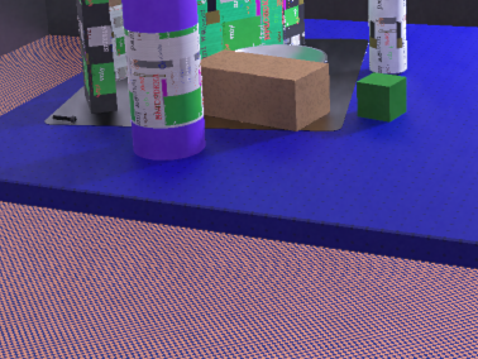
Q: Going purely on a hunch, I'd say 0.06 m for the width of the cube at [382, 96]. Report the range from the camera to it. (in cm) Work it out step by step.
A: True size ≈ 6.4 cm
Edges: (357, 97), (406, 97)
Size in pixels = 406 - 357 = 49 px
Focal length ≈ 1050 px
Distance = focal length · true size / size in pixels = 1050 · 6.4 / 49 = 137.1 cm
